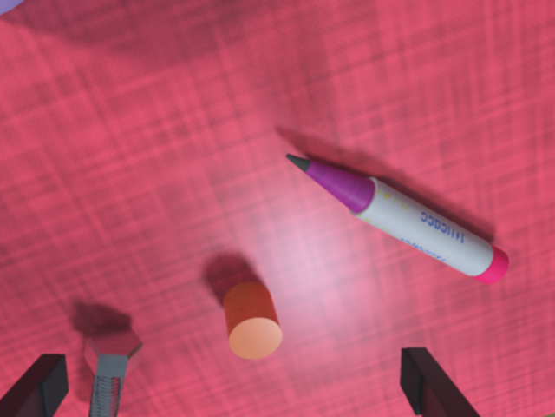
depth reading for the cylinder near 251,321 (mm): 182
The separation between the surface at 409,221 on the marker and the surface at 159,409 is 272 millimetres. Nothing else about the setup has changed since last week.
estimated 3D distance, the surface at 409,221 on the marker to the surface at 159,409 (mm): 272
